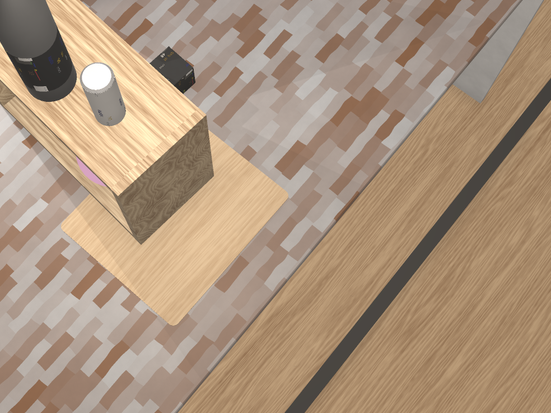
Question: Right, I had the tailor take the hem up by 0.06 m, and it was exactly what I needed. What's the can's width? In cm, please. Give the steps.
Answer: Distance from the camera ≈ 129.3 cm
Edges: (87, 99), (119, 88)
Size in pixels = √((119 - 87)² + (99 - 88)²) = 34 px
Focal length ≈ 830 px
Physical size = distance from the camera · size in pixels / focal length = 129.3 · 34 / 830 = 5.3 cm
